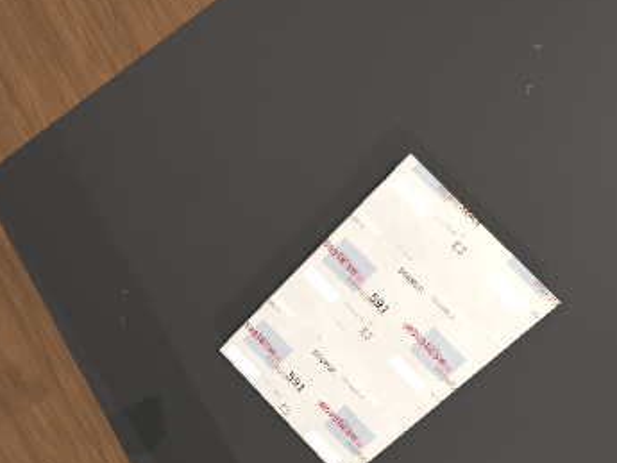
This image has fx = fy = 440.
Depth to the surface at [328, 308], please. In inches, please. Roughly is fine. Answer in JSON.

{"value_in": 14}

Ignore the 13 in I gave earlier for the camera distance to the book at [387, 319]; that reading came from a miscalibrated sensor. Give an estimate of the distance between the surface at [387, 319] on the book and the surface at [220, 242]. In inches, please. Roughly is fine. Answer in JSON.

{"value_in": 6}

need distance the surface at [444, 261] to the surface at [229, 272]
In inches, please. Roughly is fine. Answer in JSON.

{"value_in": 7}

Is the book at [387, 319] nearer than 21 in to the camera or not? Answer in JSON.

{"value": true}

